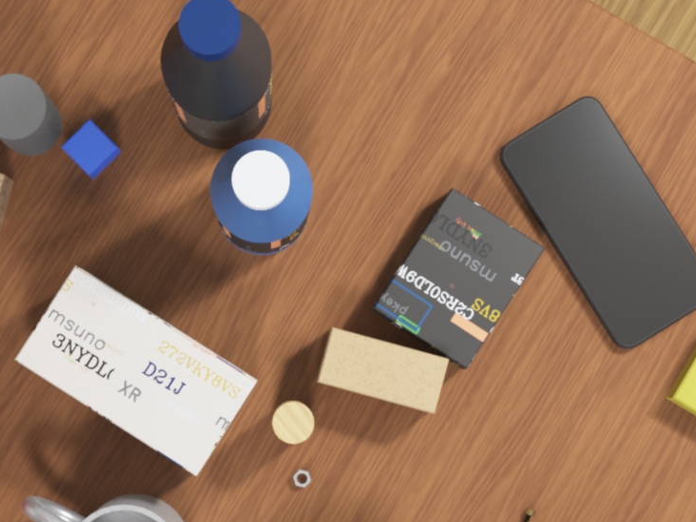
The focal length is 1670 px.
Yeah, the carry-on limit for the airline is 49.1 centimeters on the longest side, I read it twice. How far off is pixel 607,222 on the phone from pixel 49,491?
about 38 centimeters
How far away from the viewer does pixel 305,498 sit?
about 102 centimeters
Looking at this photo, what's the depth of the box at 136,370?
about 94.4 centimeters
